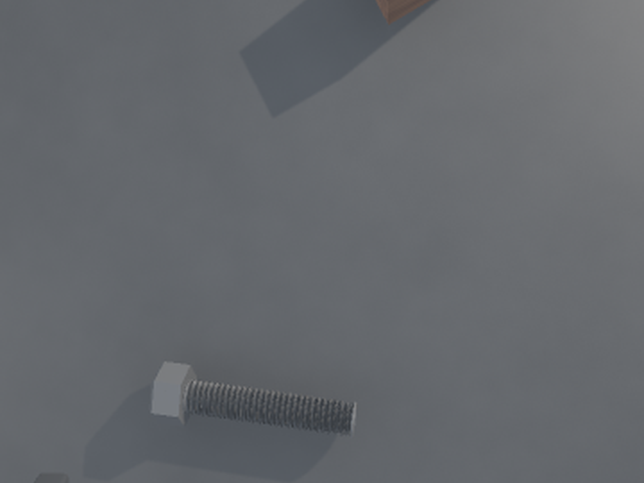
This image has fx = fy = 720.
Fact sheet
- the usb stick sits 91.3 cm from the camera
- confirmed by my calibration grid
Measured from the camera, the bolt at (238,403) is 30.8 cm away.
